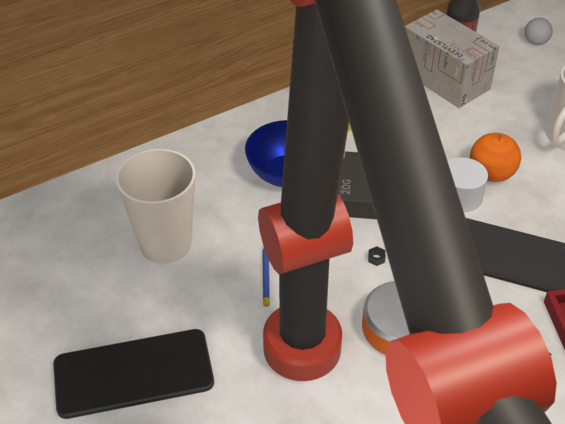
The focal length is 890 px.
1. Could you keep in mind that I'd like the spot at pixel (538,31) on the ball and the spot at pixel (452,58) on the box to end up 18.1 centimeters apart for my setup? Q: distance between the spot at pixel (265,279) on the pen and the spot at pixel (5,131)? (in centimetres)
154.7 centimeters
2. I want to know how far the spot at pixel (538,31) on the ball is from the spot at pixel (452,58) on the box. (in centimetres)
19.4 centimeters
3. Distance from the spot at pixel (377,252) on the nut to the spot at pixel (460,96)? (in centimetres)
30 centimeters
